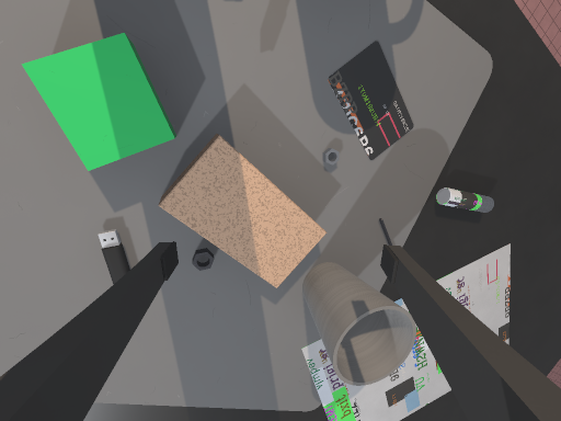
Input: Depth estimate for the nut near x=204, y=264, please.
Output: The nut near x=204, y=264 sits about 25 cm away.
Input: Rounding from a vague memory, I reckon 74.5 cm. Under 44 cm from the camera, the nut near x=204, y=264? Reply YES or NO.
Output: YES
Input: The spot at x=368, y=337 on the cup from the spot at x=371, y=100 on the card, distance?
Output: Around 21.2 cm, point to point.
